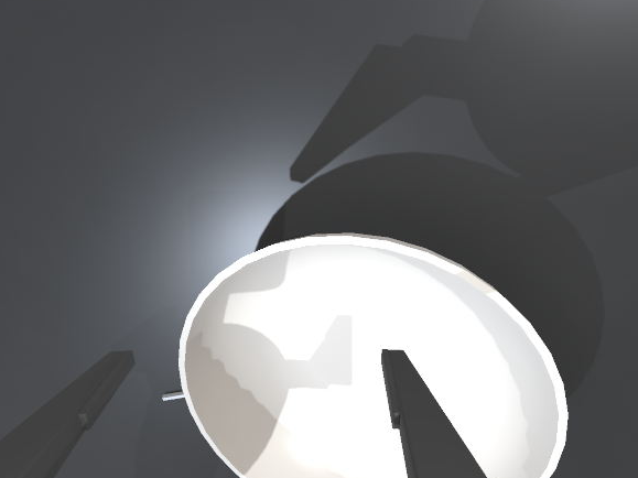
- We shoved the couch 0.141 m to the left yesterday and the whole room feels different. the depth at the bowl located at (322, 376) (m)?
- 0.213 m
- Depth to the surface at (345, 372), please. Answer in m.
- 0.208 m
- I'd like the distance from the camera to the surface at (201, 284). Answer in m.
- 0.214 m
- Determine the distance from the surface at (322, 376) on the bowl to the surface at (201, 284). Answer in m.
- 0.08 m
